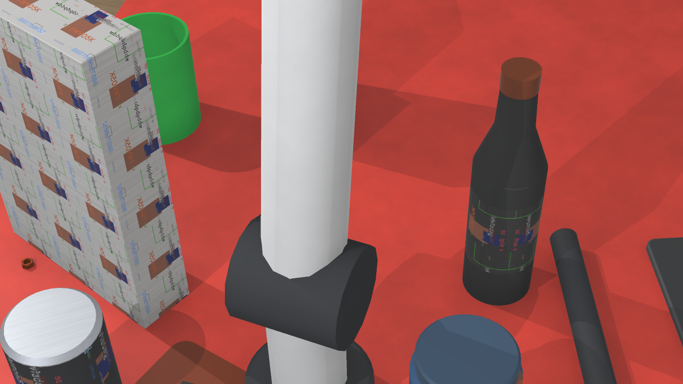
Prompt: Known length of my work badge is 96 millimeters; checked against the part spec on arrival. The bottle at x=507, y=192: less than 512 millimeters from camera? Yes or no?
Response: No.

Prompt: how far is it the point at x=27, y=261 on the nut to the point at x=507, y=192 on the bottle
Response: Just about 445 millimeters.

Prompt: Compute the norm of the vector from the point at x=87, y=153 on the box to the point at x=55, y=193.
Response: roughly 101 millimeters

